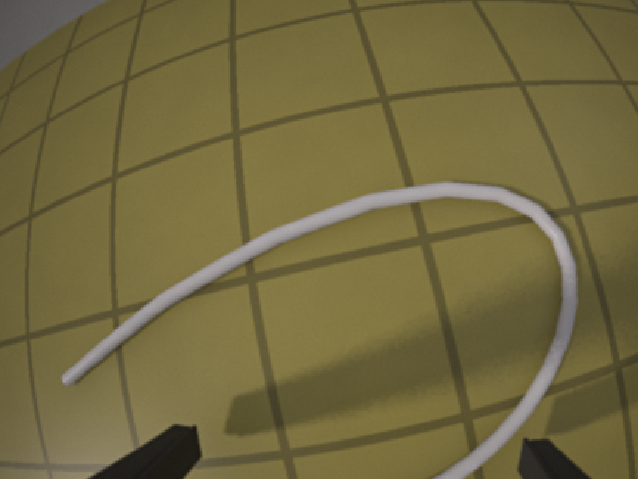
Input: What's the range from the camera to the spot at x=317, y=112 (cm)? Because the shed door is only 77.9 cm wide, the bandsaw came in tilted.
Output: roughly 14.5 cm
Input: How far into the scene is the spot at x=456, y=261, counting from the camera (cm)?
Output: roughly 11.9 cm
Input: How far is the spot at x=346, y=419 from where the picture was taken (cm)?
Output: roughly 11 cm
